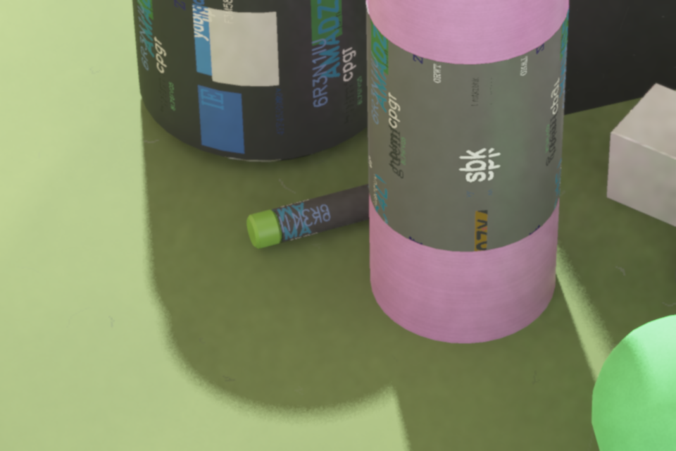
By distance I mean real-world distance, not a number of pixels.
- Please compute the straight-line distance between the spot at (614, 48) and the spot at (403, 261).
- Around 13 centimeters
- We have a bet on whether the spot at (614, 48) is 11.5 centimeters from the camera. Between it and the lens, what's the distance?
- Around 98.3 centimeters
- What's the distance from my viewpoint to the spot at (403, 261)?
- Around 90.3 centimeters
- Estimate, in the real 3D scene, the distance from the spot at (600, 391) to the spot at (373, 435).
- Around 7.9 centimeters
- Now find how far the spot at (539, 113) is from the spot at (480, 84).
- Around 2.8 centimeters
